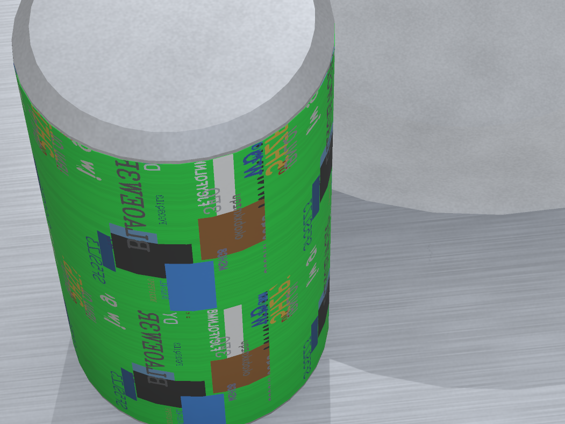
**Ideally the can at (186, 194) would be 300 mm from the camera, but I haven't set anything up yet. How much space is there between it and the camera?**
351 mm.

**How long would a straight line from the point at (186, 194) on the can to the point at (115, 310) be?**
54 mm.

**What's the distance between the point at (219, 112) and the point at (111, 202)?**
32 mm.

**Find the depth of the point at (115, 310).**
395 mm.

